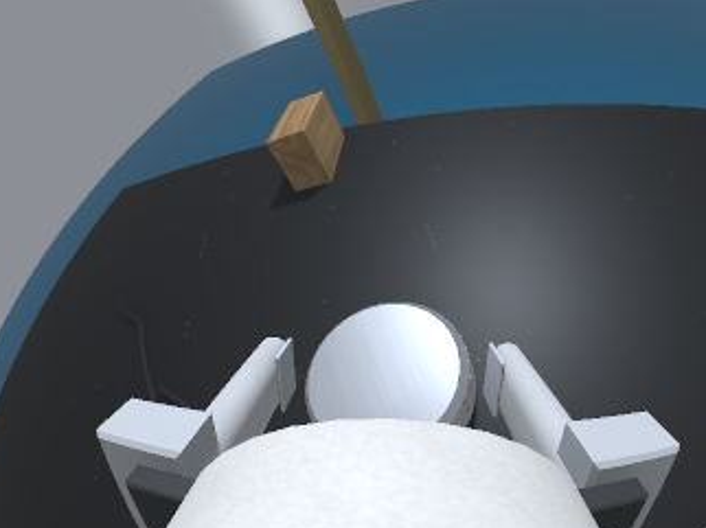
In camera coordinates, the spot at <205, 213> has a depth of 0.432 m.
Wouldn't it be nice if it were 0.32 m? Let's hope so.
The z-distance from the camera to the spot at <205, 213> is 0.432 m.
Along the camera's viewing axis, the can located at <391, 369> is 0.172 m out.
